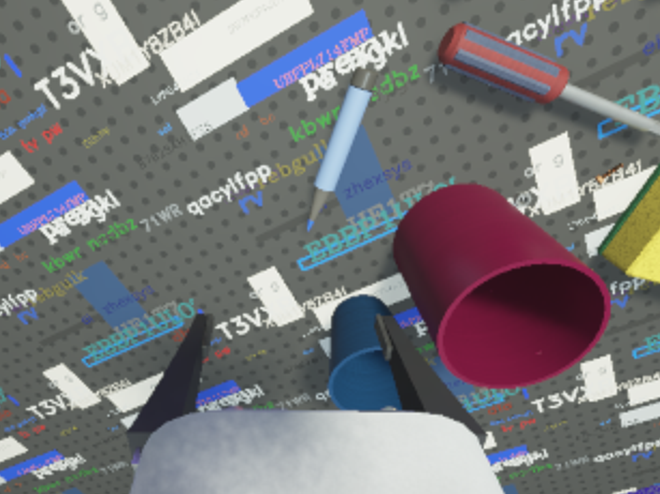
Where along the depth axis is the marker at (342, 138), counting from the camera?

~28.9 centimeters

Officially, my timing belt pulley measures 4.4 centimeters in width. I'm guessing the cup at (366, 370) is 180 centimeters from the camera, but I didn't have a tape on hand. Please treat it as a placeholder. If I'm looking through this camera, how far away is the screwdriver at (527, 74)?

~27.8 centimeters

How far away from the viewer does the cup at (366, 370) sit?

~35.9 centimeters

